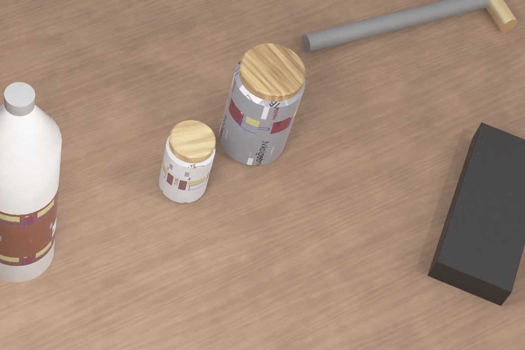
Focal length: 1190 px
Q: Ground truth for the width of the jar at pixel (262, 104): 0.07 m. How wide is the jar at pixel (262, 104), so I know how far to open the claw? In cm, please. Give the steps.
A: Real size = 7.0 cm (as stated)
There's nothing to calculate: the width is 7.0 cm.
